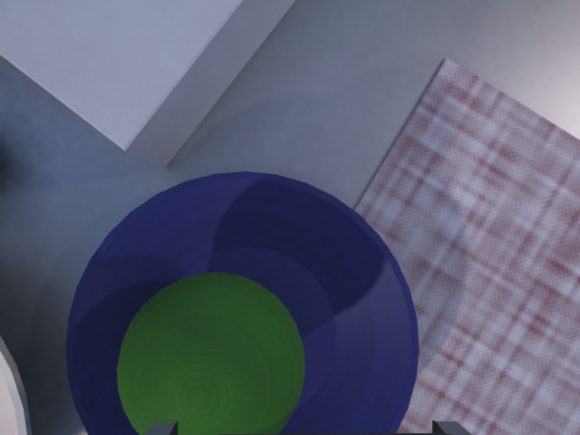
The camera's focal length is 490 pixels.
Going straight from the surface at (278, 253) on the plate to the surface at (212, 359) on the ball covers 8 centimetres.
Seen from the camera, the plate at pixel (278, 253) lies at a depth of 21 centimetres.
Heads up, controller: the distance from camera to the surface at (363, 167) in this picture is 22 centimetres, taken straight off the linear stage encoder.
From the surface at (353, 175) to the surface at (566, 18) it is 12 centimetres.
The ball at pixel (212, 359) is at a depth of 15 centimetres.
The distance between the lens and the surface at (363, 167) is 22 centimetres.
